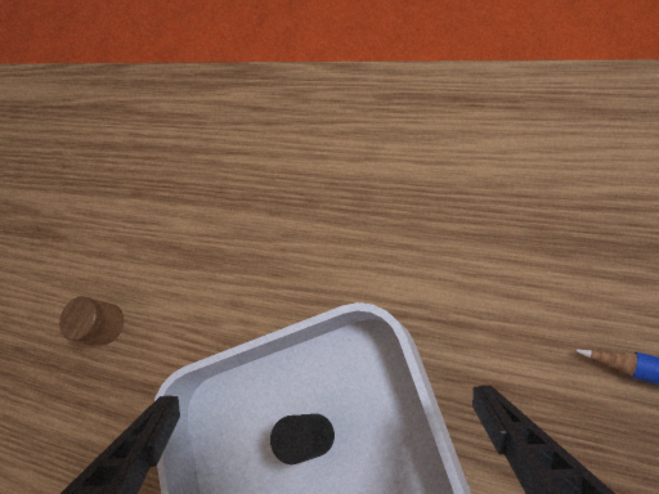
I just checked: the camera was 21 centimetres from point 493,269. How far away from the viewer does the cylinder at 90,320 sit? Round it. The camera is 24 centimetres from the cylinder at 90,320.
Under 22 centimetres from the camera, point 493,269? Yes.
